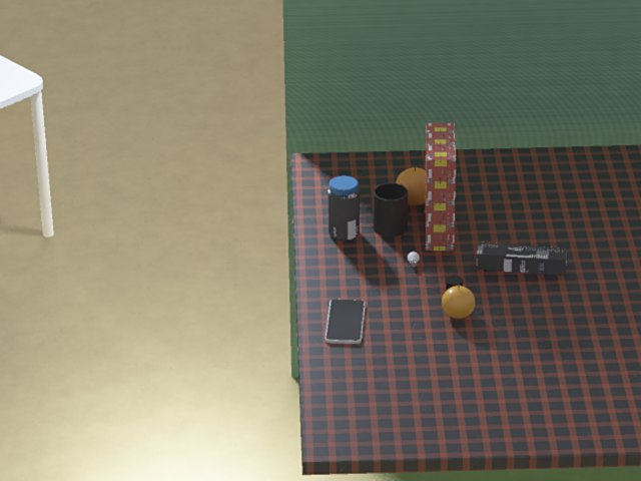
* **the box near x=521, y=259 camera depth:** 4.62 metres.
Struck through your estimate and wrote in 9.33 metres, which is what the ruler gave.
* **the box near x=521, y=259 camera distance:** 9.33 metres.
